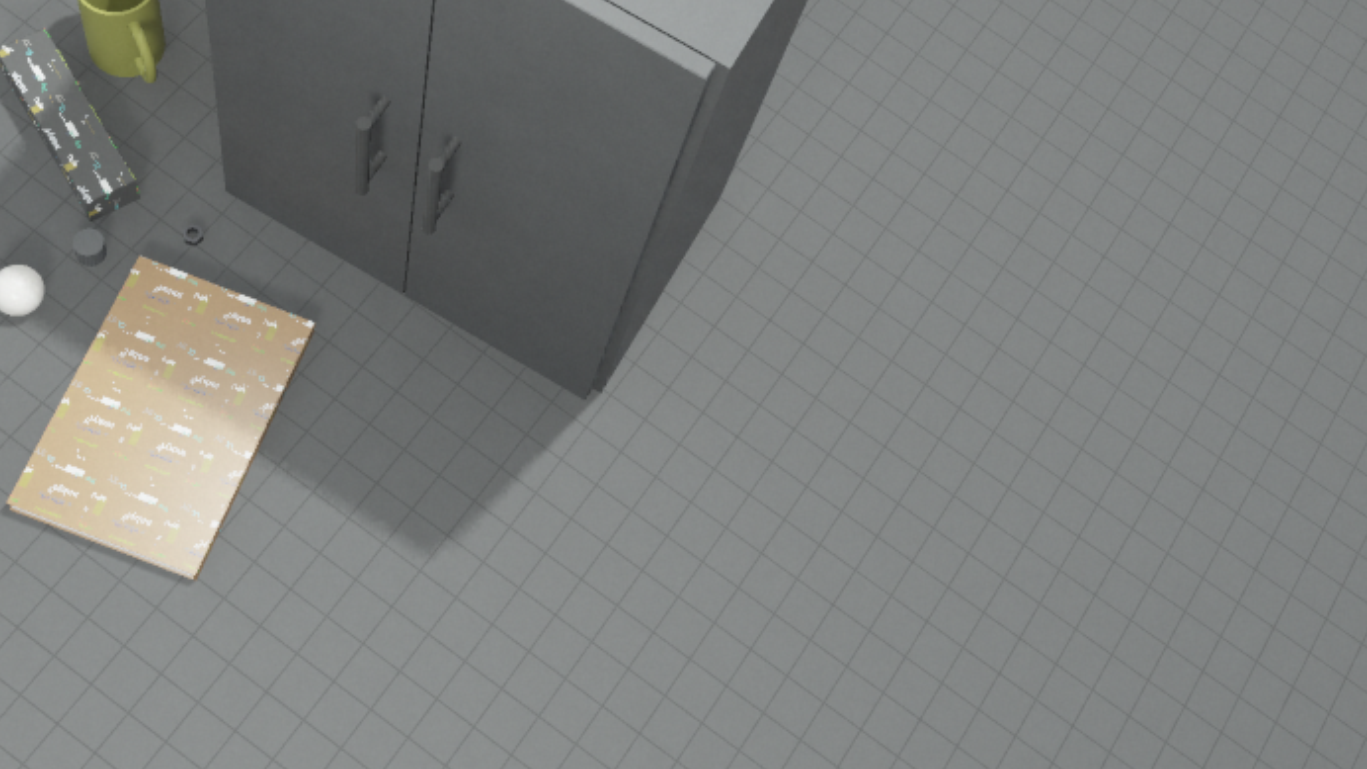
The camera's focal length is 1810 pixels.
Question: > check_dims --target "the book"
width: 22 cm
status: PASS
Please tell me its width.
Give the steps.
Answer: Actual size = 22.0 cm (your figure)
No estimate is needed, so the answer is 22.0 cm.
